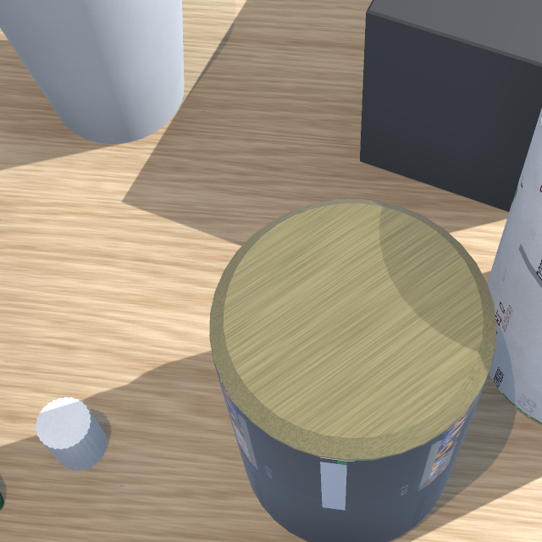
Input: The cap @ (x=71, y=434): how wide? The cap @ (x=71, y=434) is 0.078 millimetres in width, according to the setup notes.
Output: About 18 millimetres, going by the photo. Is 0.078 millimetres a typo?
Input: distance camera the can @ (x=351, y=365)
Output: 228 millimetres.
